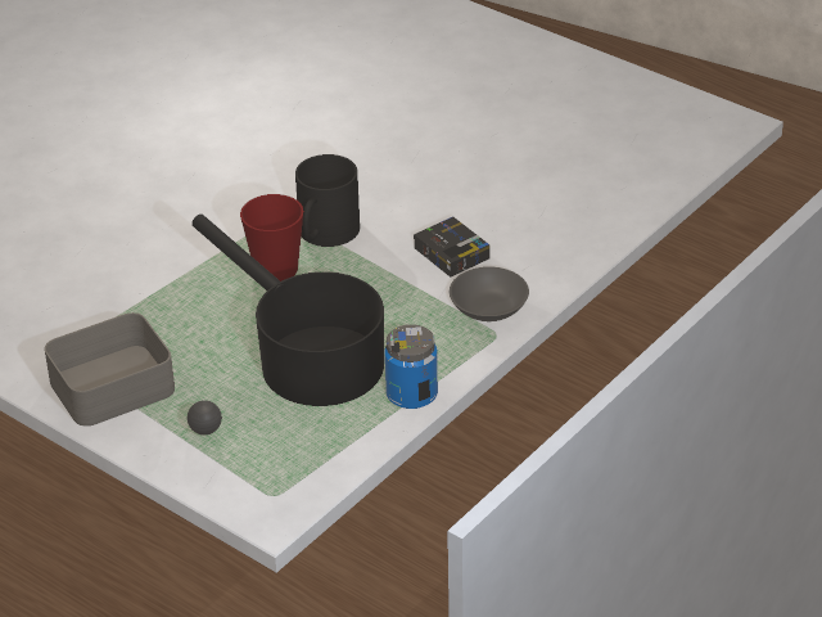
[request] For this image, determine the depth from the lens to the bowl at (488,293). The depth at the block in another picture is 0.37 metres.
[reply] about 3.01 metres
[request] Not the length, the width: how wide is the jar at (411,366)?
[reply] about 0.07 metres
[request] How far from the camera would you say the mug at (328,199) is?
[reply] about 3.05 metres
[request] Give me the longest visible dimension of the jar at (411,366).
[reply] about 0.11 metres
